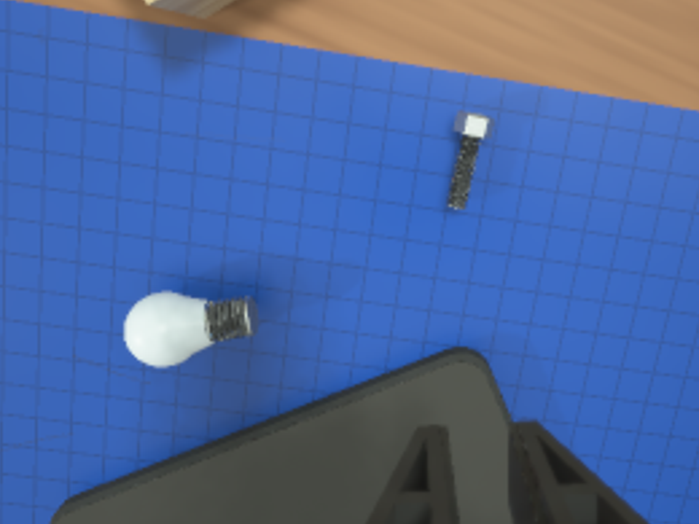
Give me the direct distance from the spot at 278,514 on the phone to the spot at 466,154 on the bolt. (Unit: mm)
124
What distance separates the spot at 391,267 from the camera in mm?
200
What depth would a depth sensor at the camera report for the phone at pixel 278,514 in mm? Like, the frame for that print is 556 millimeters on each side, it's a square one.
217
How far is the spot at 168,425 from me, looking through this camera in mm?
220
